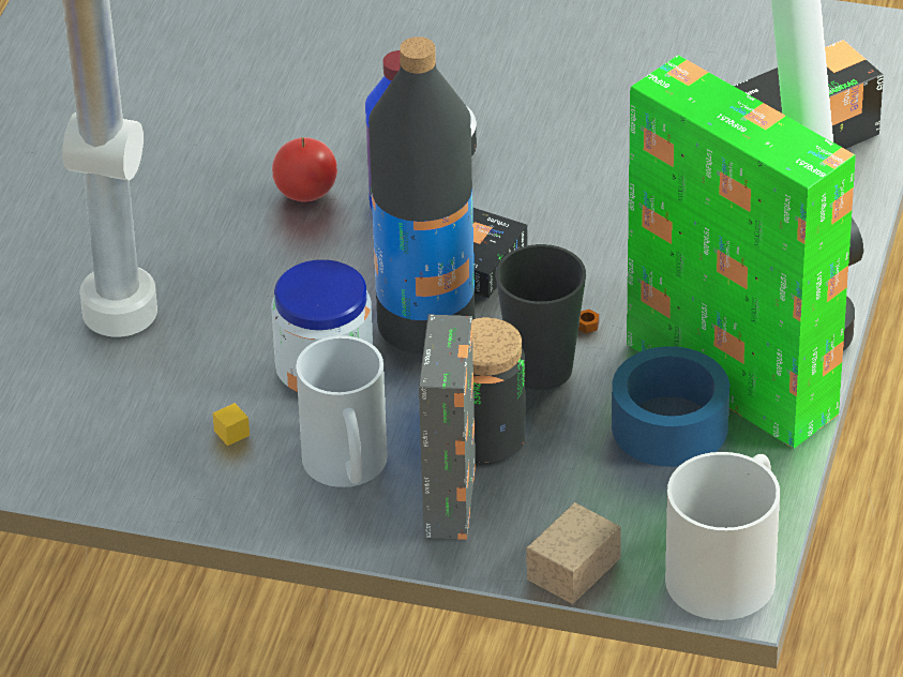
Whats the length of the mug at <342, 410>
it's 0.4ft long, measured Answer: That's given as 0.4ft.
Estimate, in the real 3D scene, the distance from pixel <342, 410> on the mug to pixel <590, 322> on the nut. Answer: I get 0.9ft.
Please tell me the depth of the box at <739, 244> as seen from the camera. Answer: 10.3ft from the camera.
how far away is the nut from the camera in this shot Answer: The depth is 10.9ft.
